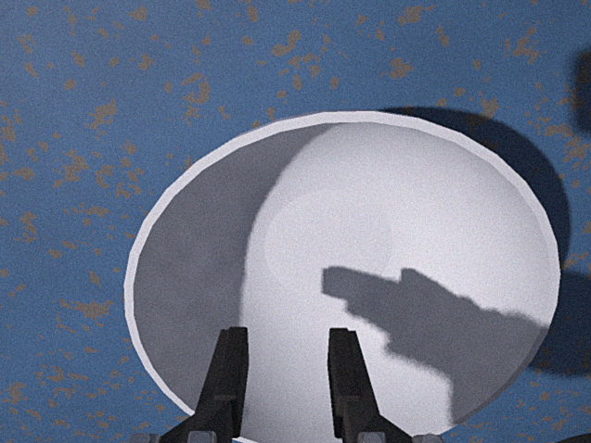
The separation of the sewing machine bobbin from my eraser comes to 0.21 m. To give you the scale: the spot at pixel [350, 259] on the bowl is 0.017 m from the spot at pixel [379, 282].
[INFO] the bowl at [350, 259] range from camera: 0.166 m.
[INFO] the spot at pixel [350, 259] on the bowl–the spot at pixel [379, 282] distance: 0.017 m.
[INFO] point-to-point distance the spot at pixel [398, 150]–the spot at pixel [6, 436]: 0.244 m.
